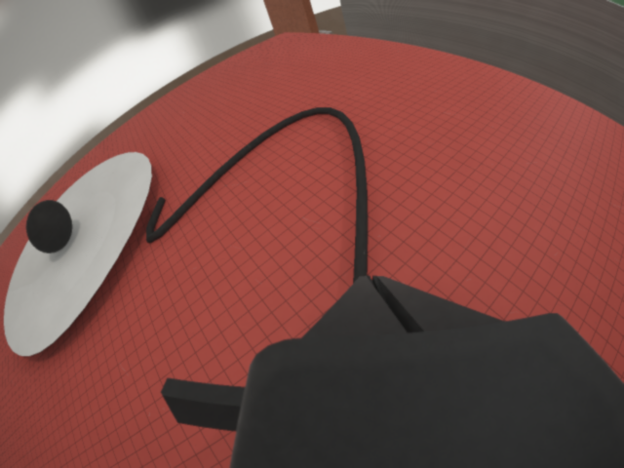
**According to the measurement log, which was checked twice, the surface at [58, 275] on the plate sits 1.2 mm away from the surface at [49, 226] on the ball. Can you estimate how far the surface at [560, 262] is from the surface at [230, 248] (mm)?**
194 mm

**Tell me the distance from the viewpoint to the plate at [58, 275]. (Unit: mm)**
211 mm

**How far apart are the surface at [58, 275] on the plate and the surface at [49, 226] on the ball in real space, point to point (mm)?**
It looks closer to 49 mm, so I'd double-check that 1.2 mm.

